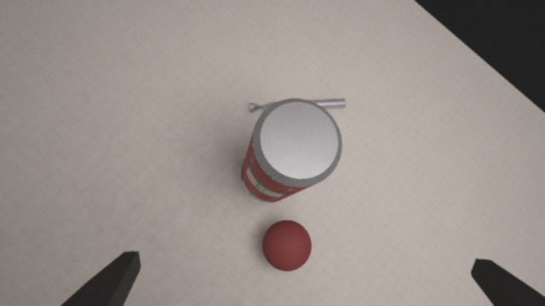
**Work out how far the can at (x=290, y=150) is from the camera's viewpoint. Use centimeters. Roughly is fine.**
18 cm

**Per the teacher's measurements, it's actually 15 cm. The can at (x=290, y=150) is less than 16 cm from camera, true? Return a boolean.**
true

